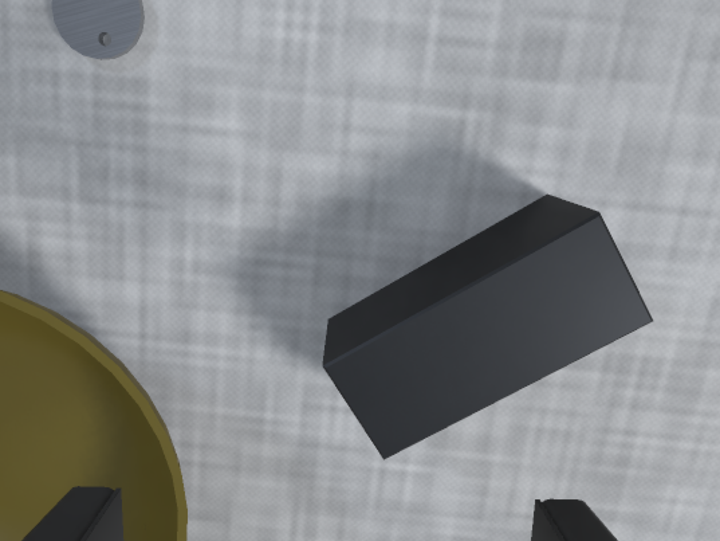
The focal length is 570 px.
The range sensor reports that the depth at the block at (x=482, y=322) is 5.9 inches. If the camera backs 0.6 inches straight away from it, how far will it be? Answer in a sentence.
That comes to 6.5 inches.

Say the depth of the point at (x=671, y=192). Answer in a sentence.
That's 7.2 inches.

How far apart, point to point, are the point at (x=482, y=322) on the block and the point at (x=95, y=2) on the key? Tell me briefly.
Straight line: 5.6 inches.

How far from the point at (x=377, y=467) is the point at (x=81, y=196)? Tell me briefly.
5.4 inches

